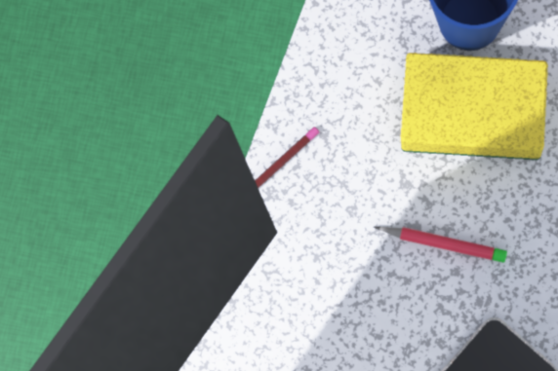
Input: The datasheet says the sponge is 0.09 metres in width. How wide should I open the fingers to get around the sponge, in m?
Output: 0.09 metres
